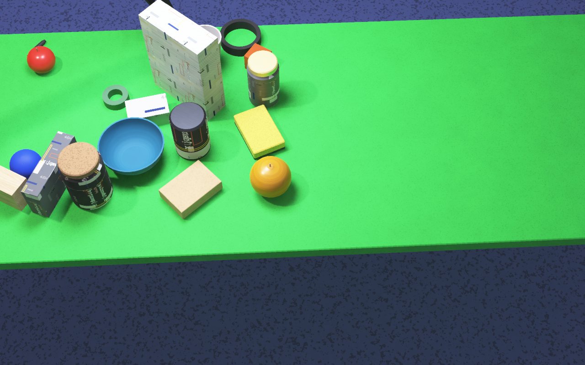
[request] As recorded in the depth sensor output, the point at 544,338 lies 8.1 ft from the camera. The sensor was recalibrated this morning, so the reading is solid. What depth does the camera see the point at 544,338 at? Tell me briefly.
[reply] According to the information above, 8.1 ft.
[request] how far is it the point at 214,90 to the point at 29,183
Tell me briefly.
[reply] 1.6 ft
